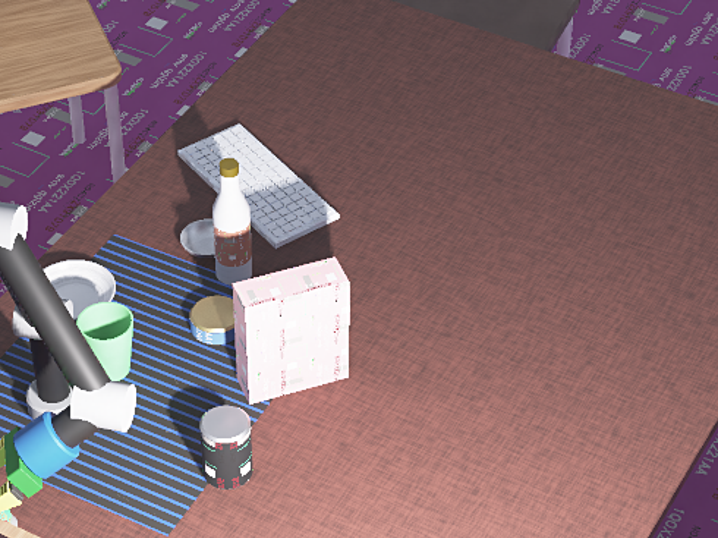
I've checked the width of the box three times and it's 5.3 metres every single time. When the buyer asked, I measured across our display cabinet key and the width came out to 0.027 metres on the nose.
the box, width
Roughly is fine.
That 5.3 metres doesn't fit this picture. I'd estimate 0.2 metres.

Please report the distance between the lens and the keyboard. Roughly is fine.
roughly 3.3 metres

